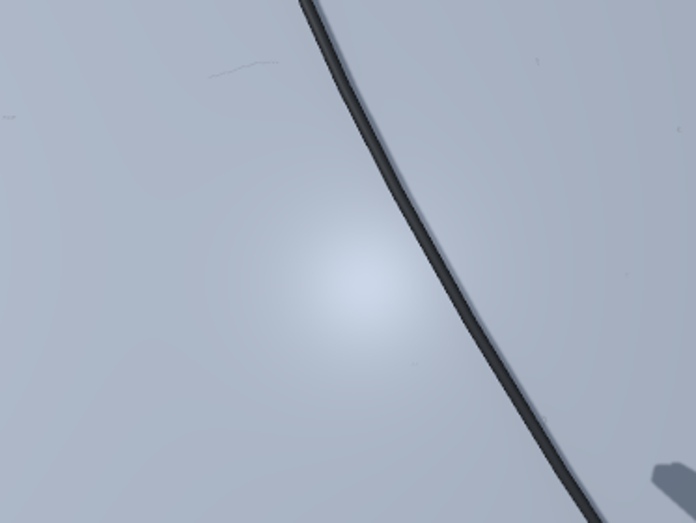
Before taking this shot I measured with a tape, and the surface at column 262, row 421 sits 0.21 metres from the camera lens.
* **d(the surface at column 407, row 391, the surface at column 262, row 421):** 0.04 metres
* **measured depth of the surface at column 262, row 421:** 0.21 metres
